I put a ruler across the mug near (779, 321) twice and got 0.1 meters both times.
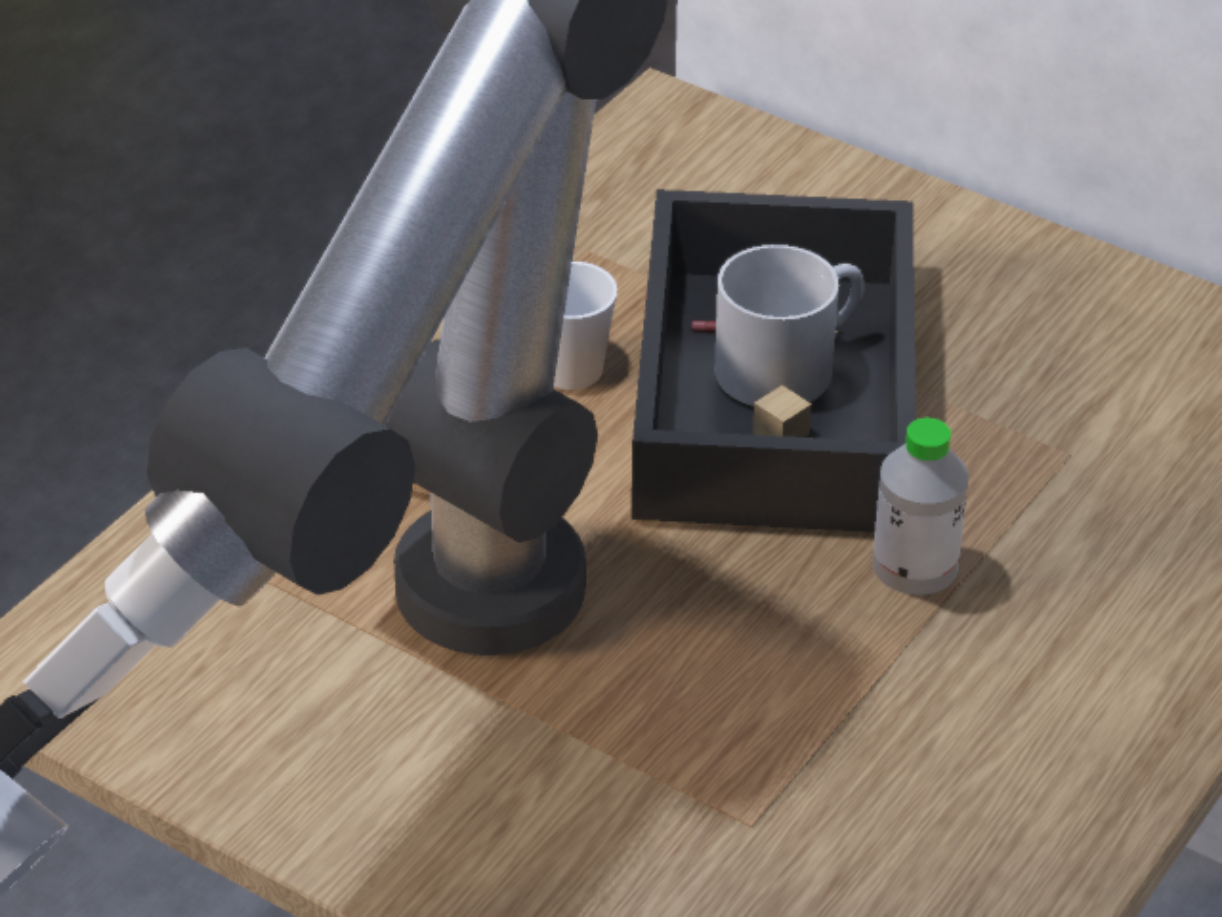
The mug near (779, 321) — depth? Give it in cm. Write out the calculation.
Actual span = 10.0 cm (given)
Endpoints: (716, 307), (834, 346)
Span in pixels = √((834 − 716)² + (346 − 307)²) = 124 px
Focal length ≈ 3010 px
Depth = focal length × actual span ÷ span in pixels = 3010 × 10.0 ÷ 124 = 242.7 cm
